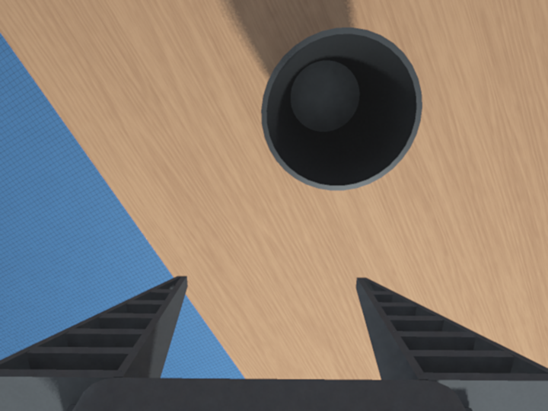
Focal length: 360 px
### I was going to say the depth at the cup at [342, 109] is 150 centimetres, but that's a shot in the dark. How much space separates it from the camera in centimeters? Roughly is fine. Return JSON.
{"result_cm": 30}

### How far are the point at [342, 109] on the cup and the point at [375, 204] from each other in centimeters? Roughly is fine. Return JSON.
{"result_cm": 9}

